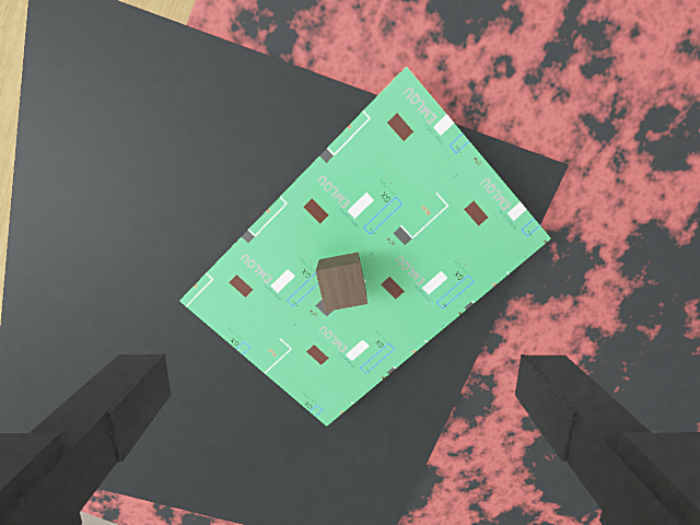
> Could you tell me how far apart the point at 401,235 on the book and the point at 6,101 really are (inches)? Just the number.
49.8
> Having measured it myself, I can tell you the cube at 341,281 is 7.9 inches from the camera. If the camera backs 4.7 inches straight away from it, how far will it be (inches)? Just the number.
12.6
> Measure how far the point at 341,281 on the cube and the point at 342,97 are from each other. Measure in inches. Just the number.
4.2
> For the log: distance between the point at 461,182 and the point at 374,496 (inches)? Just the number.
9.8
